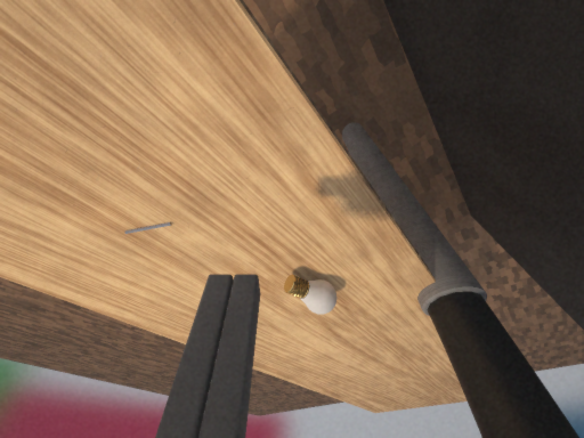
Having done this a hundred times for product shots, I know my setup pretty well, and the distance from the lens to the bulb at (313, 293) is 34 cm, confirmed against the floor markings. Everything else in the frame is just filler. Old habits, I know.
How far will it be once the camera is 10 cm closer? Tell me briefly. It works out to 24 cm.
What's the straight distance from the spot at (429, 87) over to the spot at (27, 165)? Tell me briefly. I get 111.4 cm.
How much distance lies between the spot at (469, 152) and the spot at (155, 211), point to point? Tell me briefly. 106.9 cm
